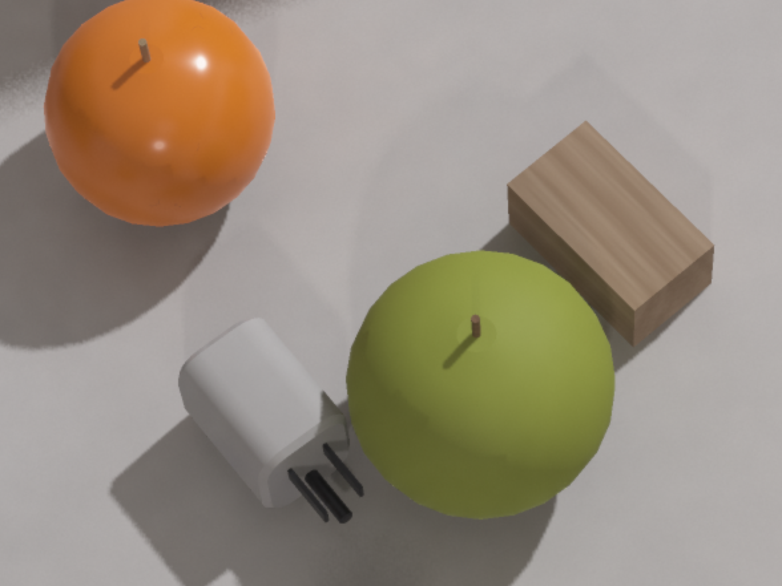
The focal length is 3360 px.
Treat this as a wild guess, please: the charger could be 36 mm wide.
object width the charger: 35 mm.
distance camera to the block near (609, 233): 993 mm.
